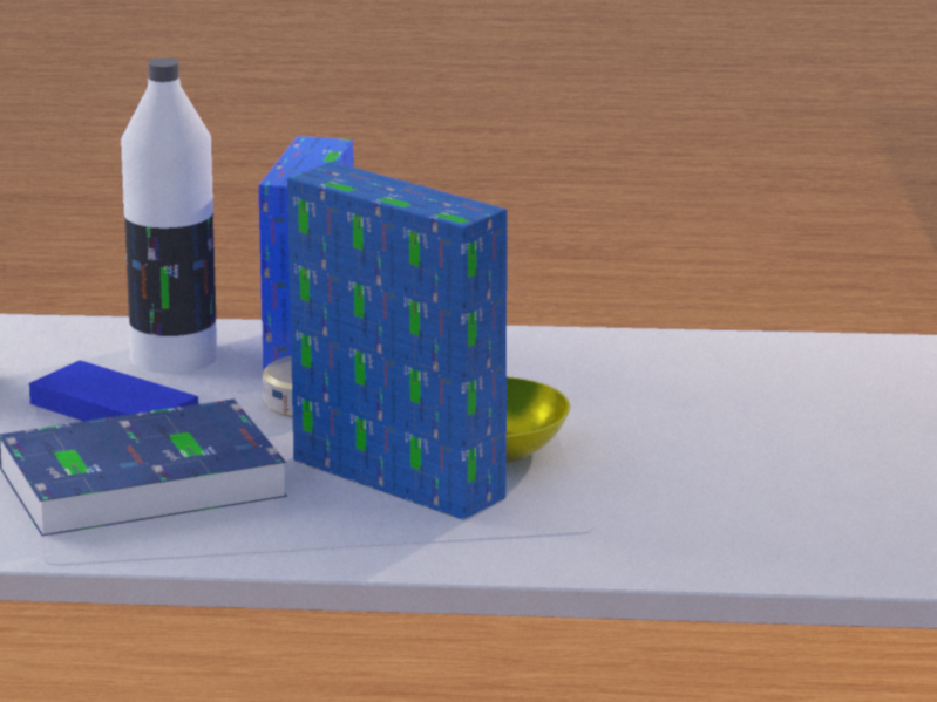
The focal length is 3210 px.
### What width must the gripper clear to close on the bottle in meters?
0.09

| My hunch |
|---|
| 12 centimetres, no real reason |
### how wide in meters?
0.09

